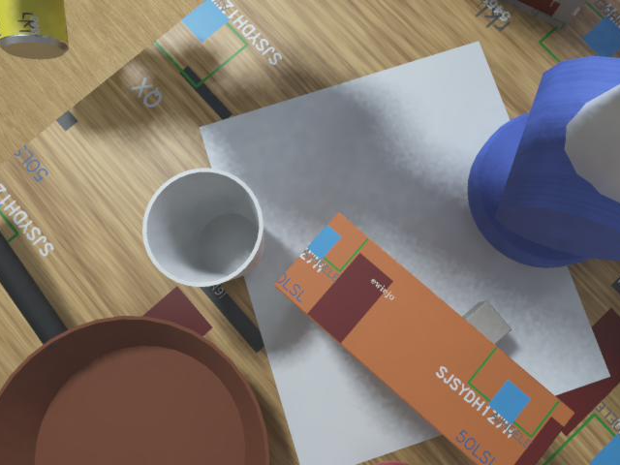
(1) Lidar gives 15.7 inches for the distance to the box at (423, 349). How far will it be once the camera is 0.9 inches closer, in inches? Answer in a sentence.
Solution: Going by the figure you gave, it's 14.8 inches.
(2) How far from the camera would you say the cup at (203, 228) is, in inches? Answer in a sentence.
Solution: The camera is 24.3 inches from the cup at (203, 228).
